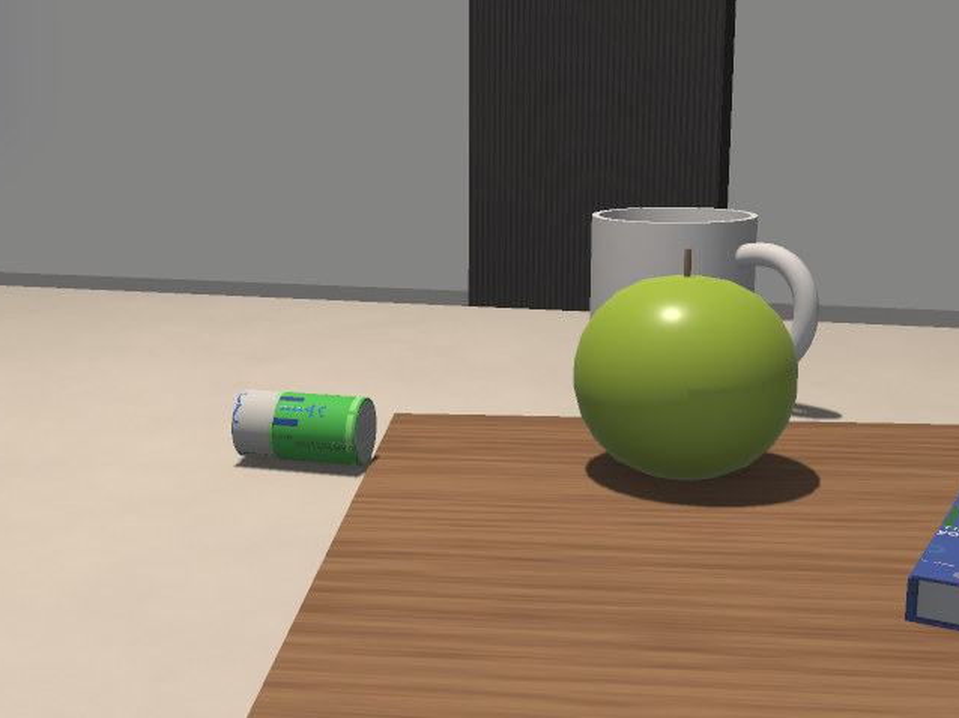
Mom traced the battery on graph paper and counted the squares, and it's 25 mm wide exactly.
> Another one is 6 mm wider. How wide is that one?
31 mm
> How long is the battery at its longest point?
55 mm
